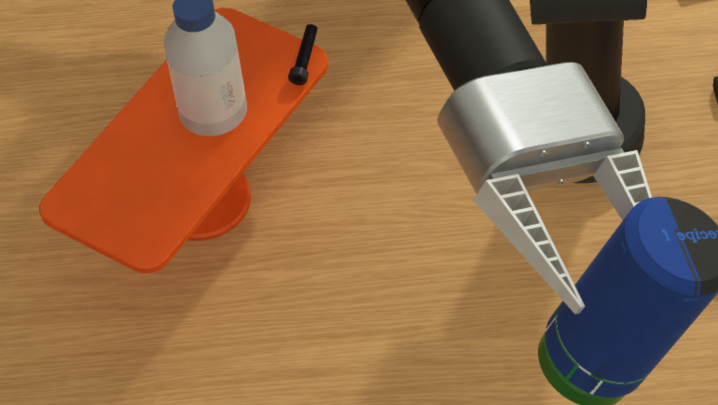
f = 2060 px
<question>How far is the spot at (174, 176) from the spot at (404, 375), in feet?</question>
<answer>0.8 ft</answer>
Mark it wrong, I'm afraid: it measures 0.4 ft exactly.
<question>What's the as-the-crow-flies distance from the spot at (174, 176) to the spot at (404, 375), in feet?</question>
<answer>0.4 ft</answer>
